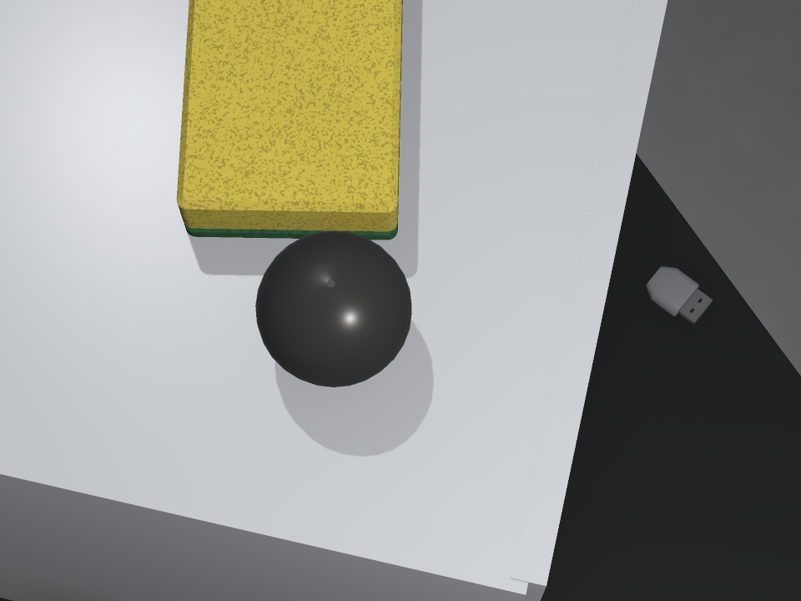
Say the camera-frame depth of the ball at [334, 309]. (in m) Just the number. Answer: 0.481
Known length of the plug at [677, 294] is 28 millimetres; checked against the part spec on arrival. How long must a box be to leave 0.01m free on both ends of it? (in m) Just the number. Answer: 0.048
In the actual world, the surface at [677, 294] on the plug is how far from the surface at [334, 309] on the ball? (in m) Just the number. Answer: 0.384
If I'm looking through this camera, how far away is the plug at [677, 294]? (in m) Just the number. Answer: 0.836
